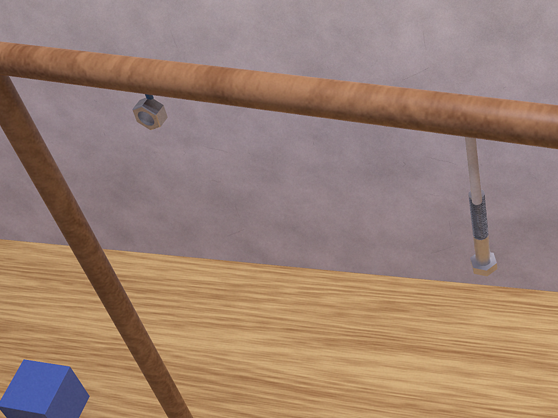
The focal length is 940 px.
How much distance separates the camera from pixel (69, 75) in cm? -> about 31.6 cm
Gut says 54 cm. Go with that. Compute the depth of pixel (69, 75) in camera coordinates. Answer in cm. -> about 31.6 cm
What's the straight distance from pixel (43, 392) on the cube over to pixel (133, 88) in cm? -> about 43.4 cm
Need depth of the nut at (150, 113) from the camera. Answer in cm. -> about 31.3 cm
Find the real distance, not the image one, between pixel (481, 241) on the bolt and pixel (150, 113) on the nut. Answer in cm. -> about 11.6 cm
